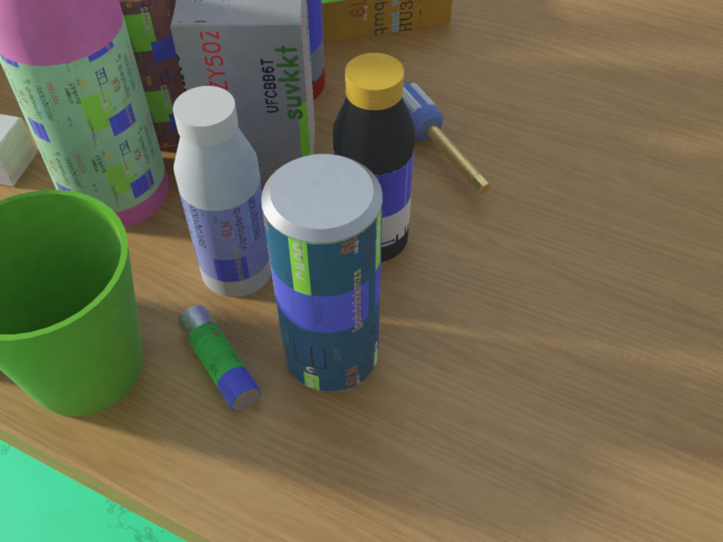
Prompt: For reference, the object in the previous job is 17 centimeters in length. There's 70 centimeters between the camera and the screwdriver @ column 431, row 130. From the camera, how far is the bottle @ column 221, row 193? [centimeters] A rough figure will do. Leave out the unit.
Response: 52

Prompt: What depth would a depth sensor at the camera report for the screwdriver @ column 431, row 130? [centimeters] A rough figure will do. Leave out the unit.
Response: 70

